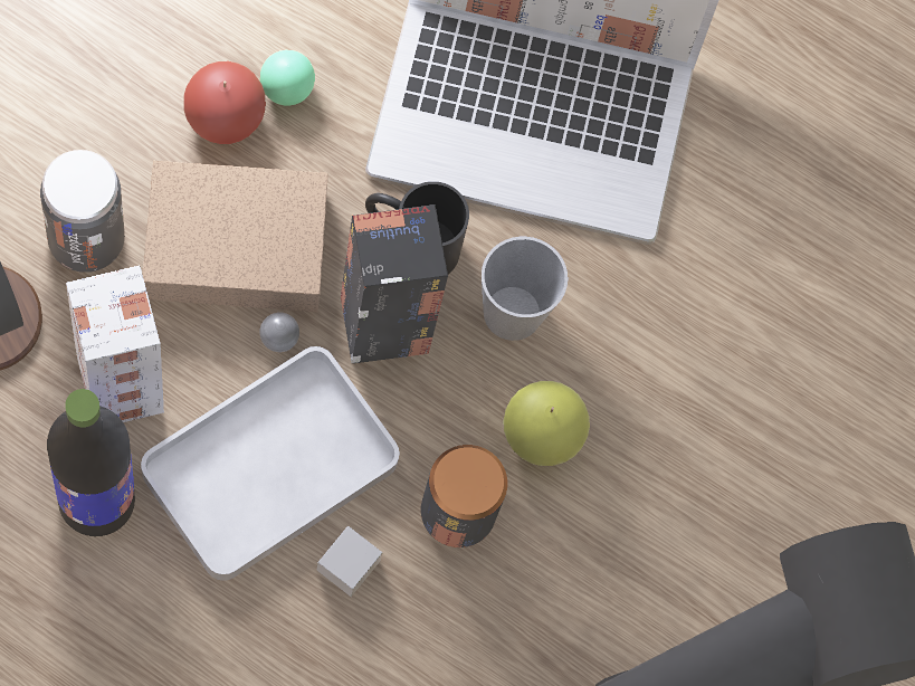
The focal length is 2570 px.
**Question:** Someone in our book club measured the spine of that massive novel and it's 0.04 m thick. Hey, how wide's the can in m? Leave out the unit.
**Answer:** 0.07

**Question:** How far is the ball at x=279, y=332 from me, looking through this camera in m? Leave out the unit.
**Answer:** 2.54

